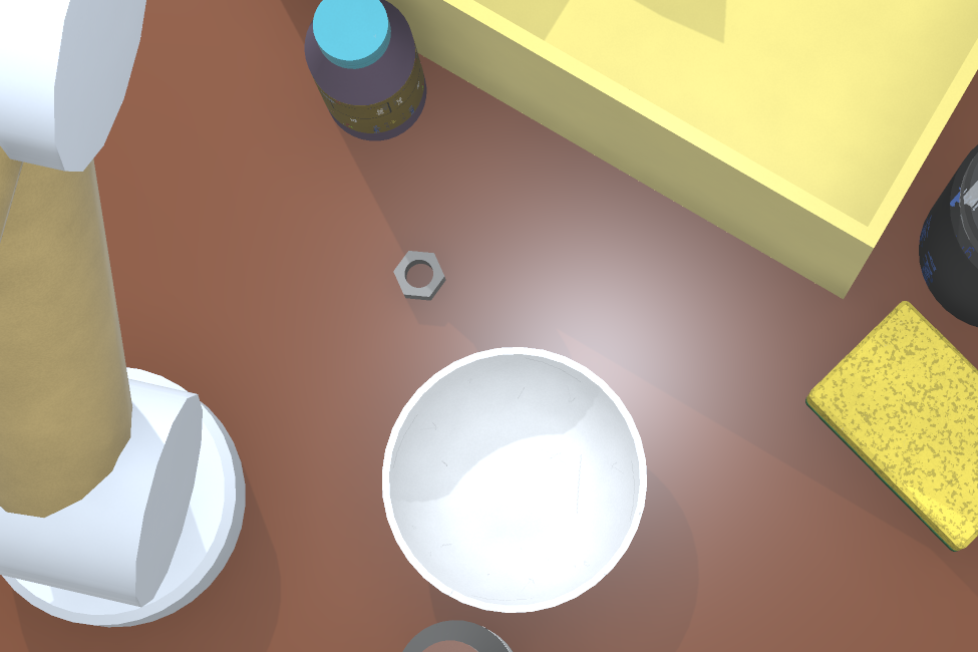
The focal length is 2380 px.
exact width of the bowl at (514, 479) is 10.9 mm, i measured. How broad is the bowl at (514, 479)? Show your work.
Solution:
10.9 mm can't be right, so I'll go by the picture.
Depth ≈ 98.9 cm
Edge pixels: (382, 479), (646, 479)
Apparent size = 646 - 382 = 264 px
Physical size = depth * apparent size / focal length = 98.9 * 264 / 2380 = 11.0 cm
